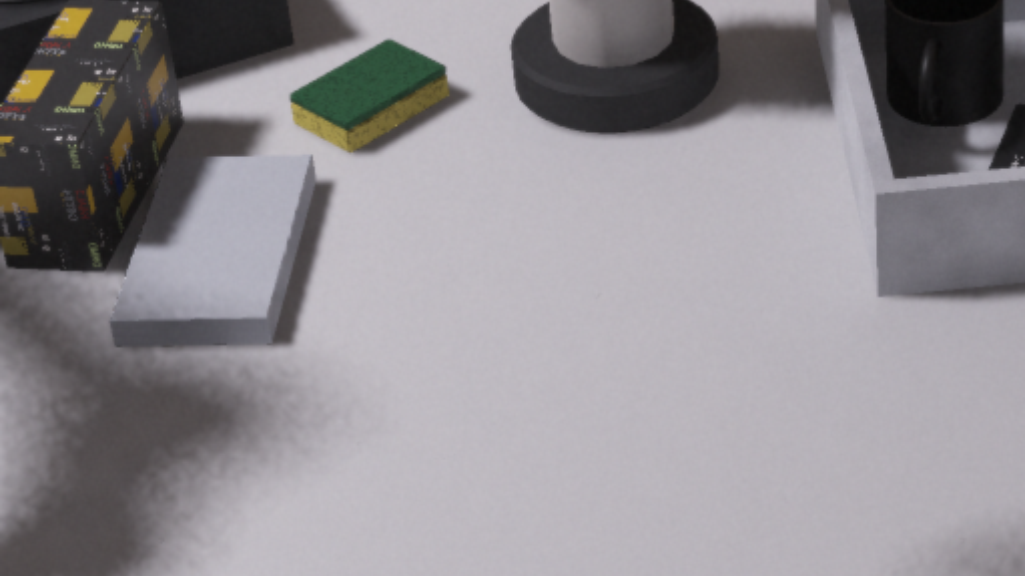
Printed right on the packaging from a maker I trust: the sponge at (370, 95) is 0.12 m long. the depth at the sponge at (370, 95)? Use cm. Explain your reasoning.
Real size = 12.0 cm (your figure)
Opposite edges: (308, 130), (432, 60)
Size in pixels = sqrt((432 - 308)**2 + (130 - 60)**2) = 142 px
Focal length ~ 2830 px
Depth = focal length * real size / size in pixels = 2830 * 12.0 / 142 = 239.2 cm
